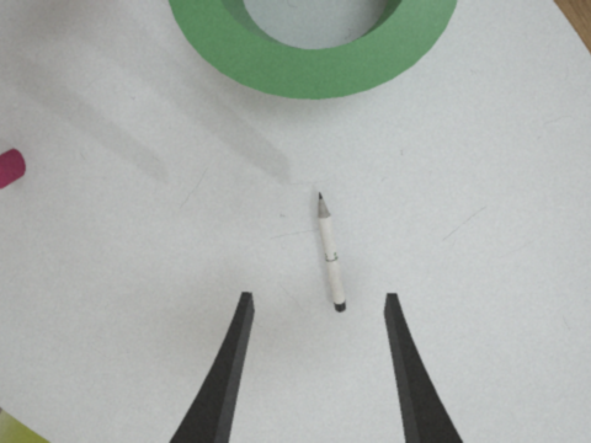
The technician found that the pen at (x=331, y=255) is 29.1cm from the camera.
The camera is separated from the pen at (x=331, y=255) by 29.1cm.
